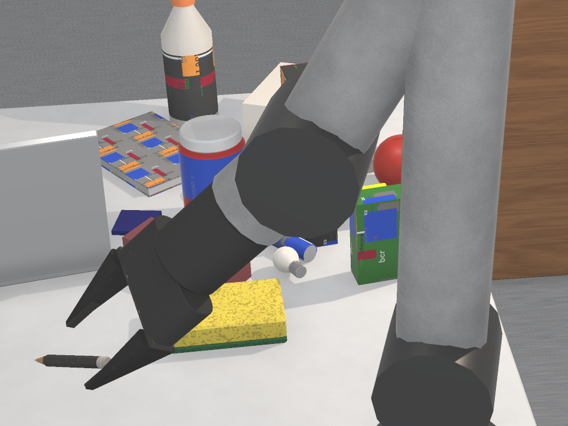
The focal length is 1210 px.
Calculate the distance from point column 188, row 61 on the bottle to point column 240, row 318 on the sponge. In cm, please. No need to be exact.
47 cm.

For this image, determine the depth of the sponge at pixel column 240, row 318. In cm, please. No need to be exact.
115 cm.

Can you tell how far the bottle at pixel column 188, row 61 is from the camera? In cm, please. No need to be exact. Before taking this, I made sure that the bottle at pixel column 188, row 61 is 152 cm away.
152 cm.

